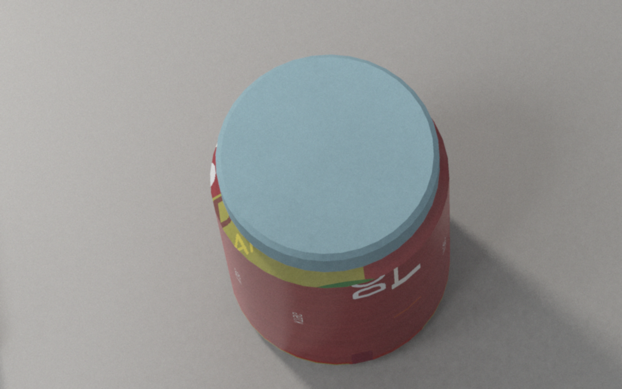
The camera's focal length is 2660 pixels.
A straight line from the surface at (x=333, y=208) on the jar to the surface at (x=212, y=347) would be 12.5 cm long.
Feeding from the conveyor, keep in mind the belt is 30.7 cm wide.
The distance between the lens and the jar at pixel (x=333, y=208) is 93.9 cm.
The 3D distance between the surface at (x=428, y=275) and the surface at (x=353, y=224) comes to 6.3 cm.
